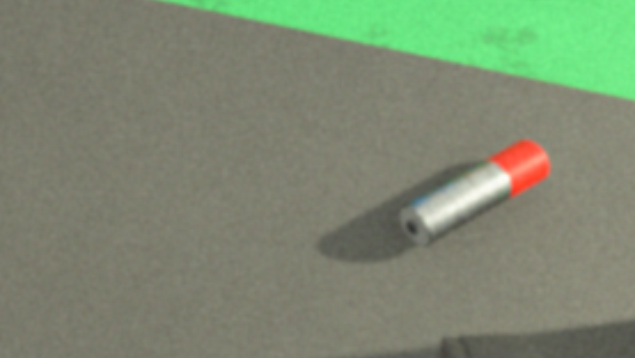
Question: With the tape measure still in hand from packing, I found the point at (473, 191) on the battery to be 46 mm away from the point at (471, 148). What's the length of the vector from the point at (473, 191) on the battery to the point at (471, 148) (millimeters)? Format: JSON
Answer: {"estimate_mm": 46}

